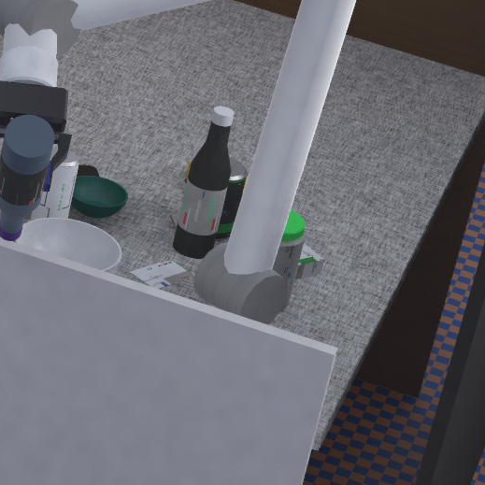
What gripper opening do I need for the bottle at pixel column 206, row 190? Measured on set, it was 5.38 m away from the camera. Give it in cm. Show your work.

Distance = 538.0 cm (given)
Edges: (188, 177), (227, 186)
Apparent size = √((227 − 188)² + (186 − 177)²) = 40 px
Focal length ≈ 2830 px
Real size = distance × apparent size / focal length = 538.0 × 40 / 2830 = 7.6 cm
